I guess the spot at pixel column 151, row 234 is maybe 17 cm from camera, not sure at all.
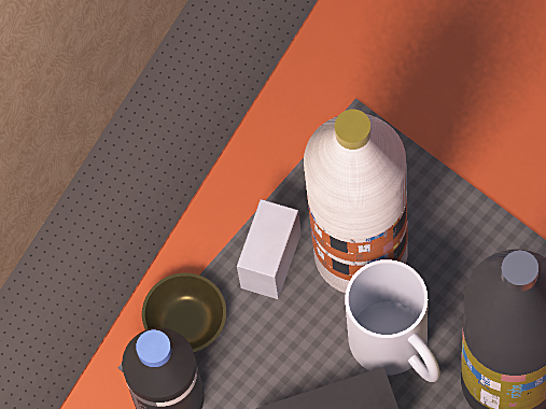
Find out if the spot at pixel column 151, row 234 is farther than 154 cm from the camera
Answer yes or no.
Yes

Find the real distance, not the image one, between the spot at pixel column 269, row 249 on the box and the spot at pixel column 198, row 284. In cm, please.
approx 8 cm

